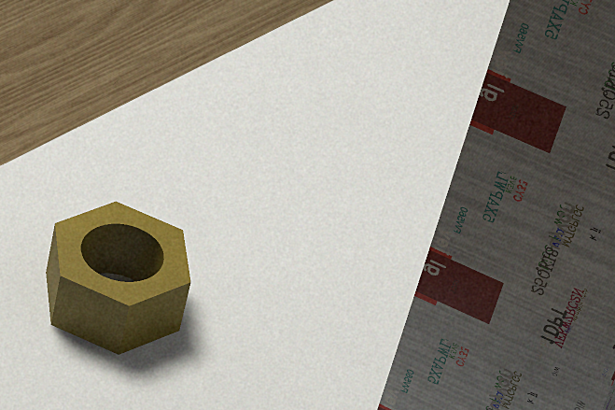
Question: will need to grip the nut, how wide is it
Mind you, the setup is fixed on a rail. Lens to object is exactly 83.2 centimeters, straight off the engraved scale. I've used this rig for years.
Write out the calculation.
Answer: Depth = 83.2 cm (as stated)
Edge pixels: (47, 261), (186, 294)
Apparent size = sqrt((186 - 47)^2 + (294 - 261)^2) = 143 px
Focal length ≈ 2630 px
Real size = depth * apparent size / focal length = 83.2 * 143 / 2630 = 4.5 cm
